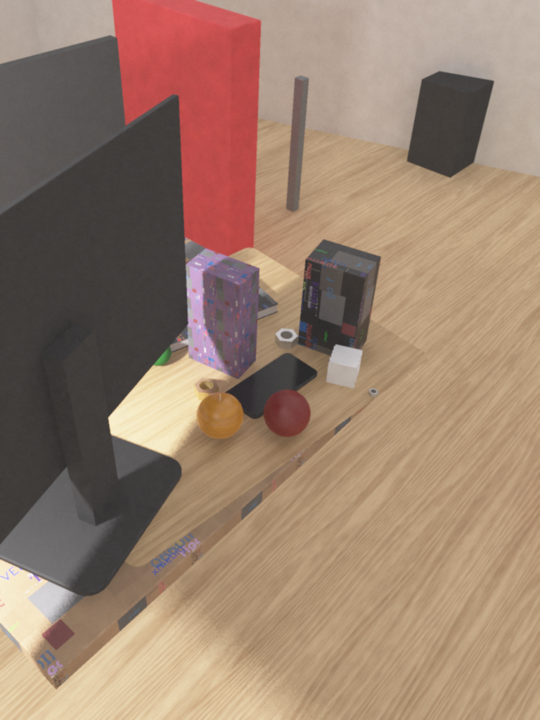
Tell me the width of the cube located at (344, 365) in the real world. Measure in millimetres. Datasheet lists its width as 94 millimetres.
94 millimetres.
